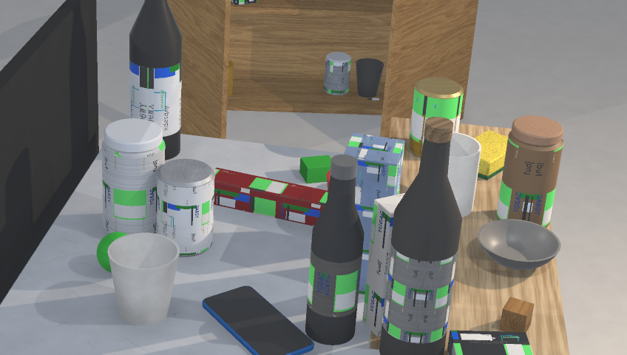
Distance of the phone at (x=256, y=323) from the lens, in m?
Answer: 1.52 m
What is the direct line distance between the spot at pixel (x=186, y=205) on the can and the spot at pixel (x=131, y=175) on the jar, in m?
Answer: 0.08 m
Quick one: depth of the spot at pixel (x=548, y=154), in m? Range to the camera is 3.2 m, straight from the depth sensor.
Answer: 3.2 m
